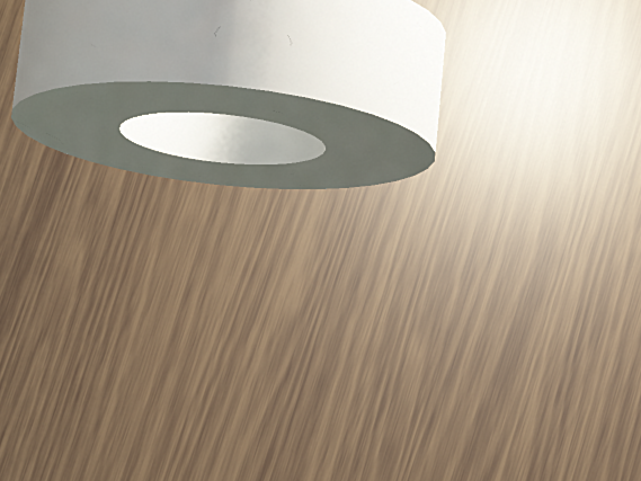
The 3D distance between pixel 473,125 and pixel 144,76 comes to 15.5 in.
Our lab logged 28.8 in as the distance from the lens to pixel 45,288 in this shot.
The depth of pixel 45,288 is 28.8 in.
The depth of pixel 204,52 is 14.2 in.
